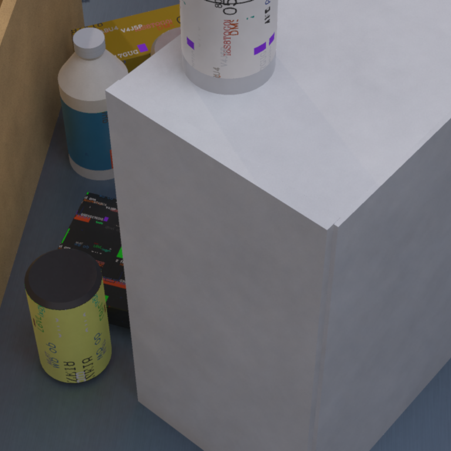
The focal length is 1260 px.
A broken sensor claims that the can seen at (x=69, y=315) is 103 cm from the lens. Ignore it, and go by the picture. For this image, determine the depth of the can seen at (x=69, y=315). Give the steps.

Real span ≈ 6.4 cm
Endpoints: (32, 323), (105, 308)
Span in the image = √((105 − 32)² + (323 − 308)²) = 75 px
Depth = focal length × real span ÷ span in the image = 1260 × 6.4 ÷ 75 = 107.5 cm
